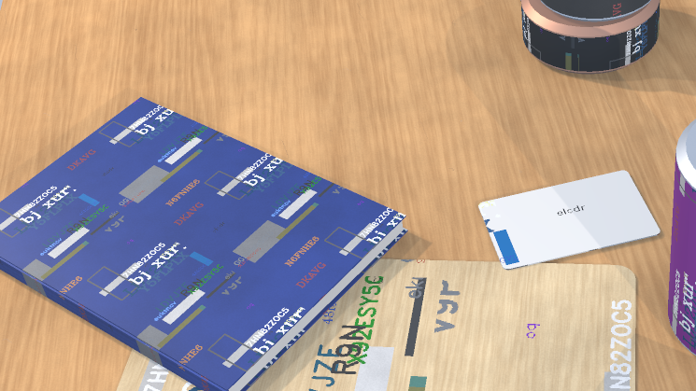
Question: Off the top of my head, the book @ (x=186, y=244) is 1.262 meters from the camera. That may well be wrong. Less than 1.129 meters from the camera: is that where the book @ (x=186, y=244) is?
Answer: Yes.

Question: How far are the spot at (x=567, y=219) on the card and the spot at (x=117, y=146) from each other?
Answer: I get 0.27 meters.

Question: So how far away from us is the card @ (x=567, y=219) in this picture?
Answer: Close to 0.675 meters.

